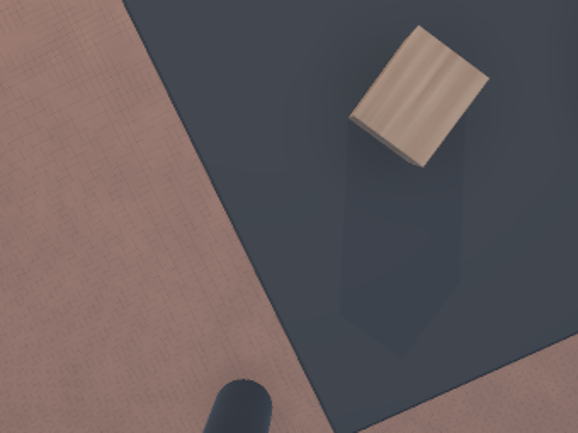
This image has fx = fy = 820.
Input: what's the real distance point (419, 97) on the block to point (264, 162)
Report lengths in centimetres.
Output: Roughly 9.8 centimetres.
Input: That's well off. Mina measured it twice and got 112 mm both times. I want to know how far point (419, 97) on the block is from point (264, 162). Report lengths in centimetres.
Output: Straight line: 11.2 centimetres.
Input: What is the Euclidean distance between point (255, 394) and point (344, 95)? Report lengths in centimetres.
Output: Straight line: 96.8 centimetres.
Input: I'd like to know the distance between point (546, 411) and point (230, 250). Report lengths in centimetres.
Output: It comes to 62.4 centimetres.
